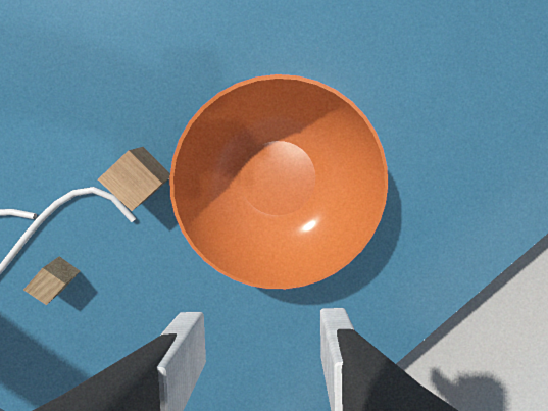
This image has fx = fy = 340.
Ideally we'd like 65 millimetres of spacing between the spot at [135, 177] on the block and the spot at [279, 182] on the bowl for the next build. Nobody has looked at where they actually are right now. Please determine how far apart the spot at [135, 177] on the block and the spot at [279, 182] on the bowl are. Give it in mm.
137

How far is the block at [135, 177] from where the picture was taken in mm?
314

